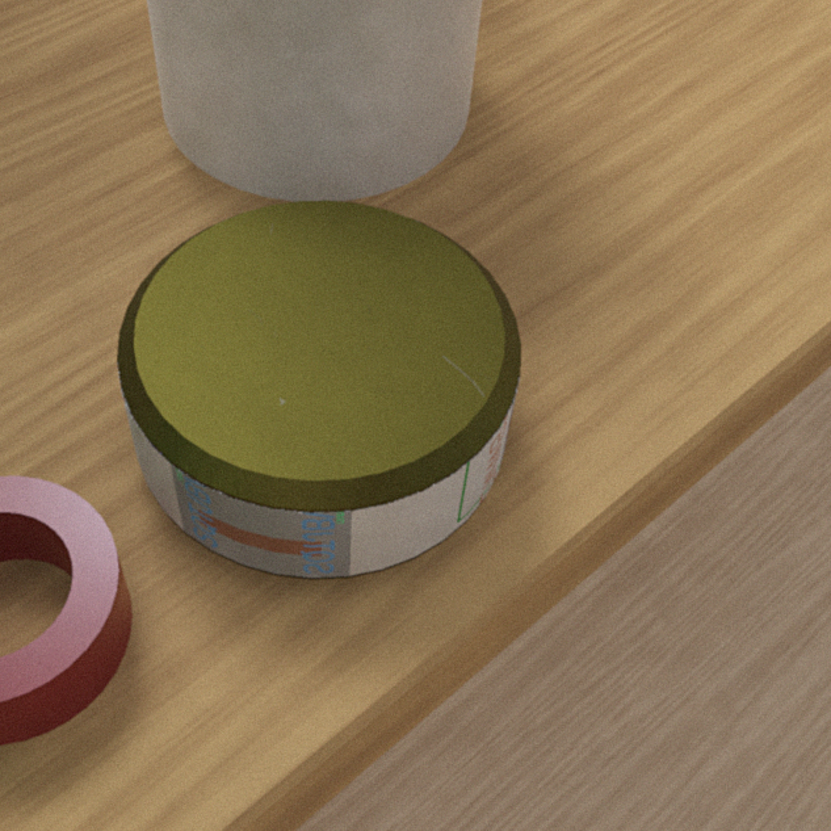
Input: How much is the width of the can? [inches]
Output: 3.1
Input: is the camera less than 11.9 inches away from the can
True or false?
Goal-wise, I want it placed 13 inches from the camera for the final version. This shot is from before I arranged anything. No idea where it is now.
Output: true
